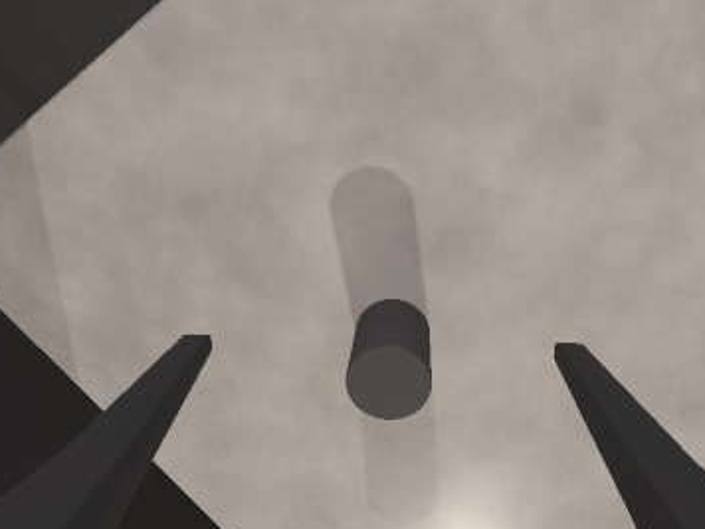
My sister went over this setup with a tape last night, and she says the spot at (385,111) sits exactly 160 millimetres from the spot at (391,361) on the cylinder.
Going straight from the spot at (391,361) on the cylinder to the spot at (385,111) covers 160 millimetres.
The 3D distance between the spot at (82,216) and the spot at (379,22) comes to 250 millimetres.
